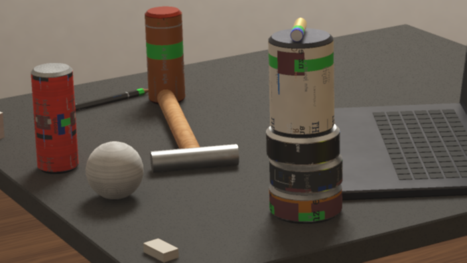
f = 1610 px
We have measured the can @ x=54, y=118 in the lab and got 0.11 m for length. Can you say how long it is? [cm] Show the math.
Physical span ≈ 11.0 cm (as stated)
There's nothing to calculate: the length is 11.0 cm.
